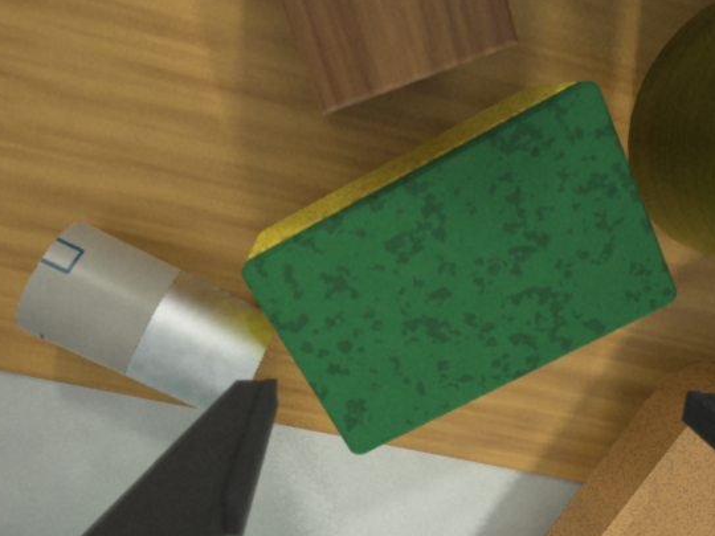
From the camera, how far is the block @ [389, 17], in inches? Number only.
4
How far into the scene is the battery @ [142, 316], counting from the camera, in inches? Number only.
5.6
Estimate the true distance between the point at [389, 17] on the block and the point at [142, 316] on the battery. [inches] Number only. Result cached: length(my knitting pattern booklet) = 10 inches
3.7
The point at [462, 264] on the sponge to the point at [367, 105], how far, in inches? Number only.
2.3
